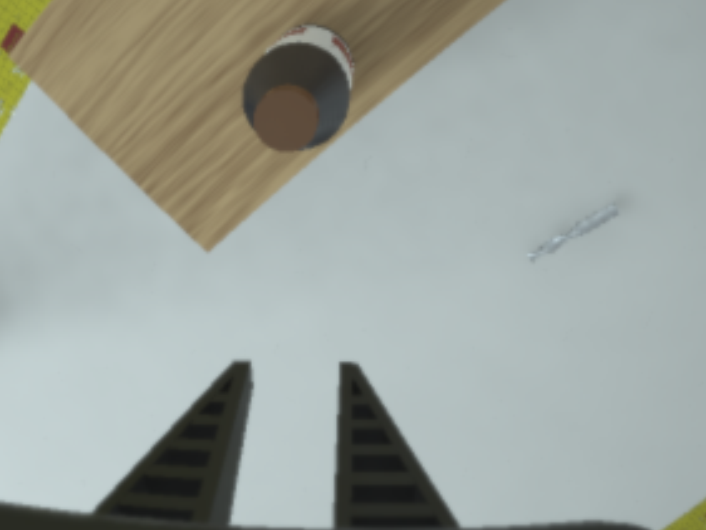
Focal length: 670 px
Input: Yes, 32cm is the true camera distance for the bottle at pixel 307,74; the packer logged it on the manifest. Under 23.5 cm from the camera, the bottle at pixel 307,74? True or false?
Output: false
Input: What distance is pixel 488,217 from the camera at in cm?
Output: about 49 cm
